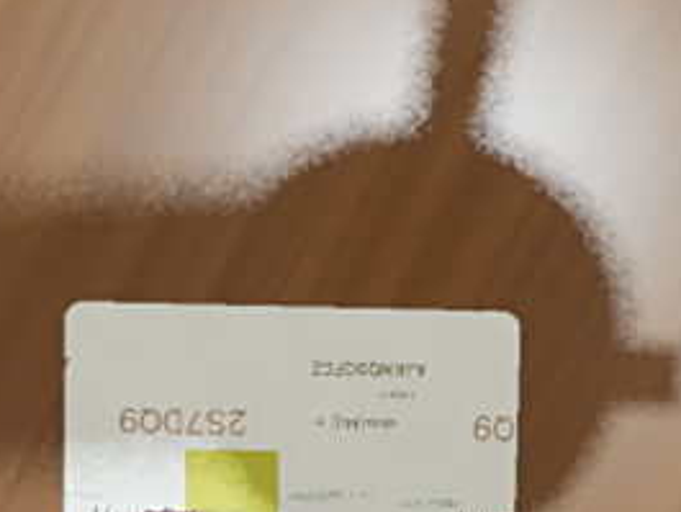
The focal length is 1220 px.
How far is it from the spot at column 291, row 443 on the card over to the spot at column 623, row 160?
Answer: I'd say 0.083 m.
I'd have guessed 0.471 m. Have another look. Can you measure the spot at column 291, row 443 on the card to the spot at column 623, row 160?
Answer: Roughly 0.083 m in a straight line.
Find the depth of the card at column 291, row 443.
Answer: About 0.241 m from the camera.
